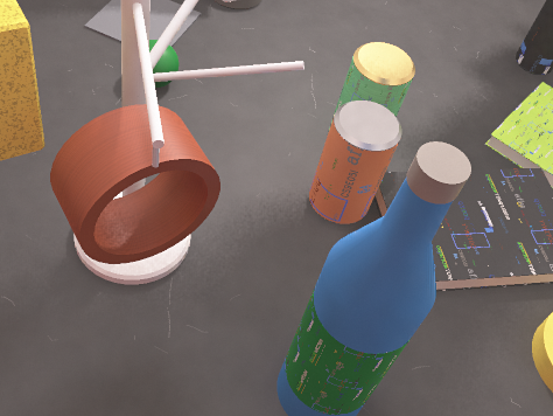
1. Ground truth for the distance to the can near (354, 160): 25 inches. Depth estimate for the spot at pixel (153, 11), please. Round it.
34 inches
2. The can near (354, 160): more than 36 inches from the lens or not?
No
